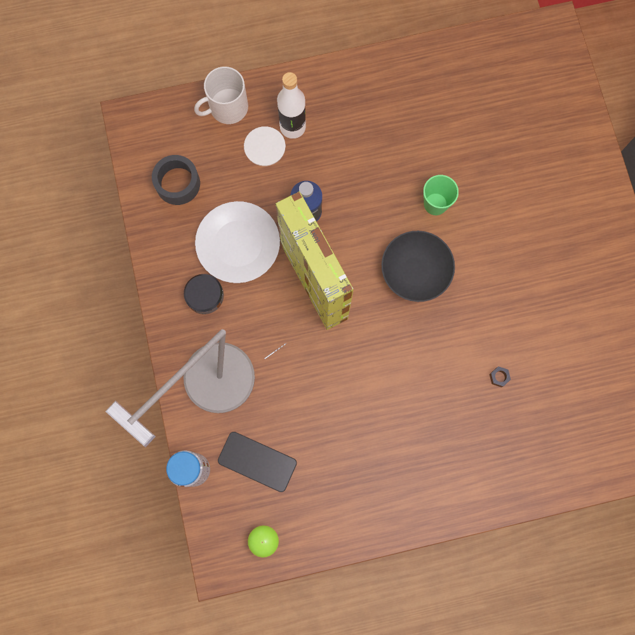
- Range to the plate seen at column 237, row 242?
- Approximately 6.2ft
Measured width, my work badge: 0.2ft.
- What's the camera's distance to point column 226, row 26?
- Approximately 9.3ft
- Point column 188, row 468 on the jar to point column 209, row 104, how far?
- Approximately 2.7ft
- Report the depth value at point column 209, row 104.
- Approximately 6.2ft
